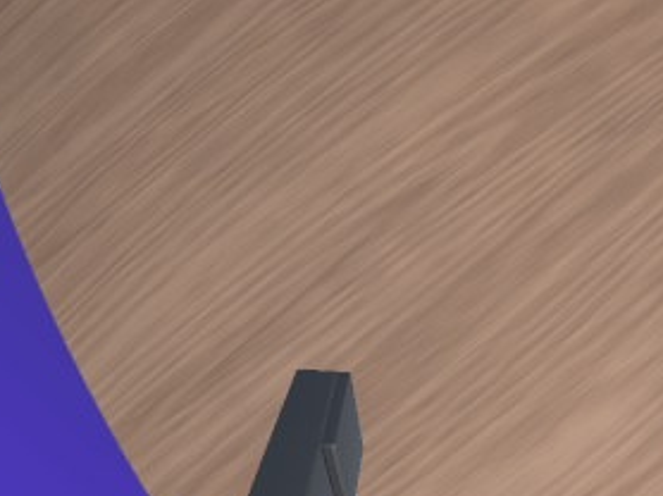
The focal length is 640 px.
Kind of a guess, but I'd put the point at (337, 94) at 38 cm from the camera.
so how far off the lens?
23.8 cm
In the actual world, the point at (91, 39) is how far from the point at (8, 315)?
61.6 cm
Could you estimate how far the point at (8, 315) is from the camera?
78 cm
